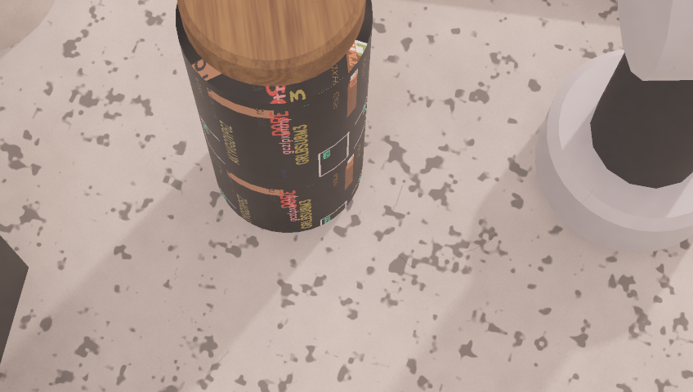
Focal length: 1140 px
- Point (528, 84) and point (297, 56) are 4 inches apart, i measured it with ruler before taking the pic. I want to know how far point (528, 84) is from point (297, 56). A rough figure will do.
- 4 inches
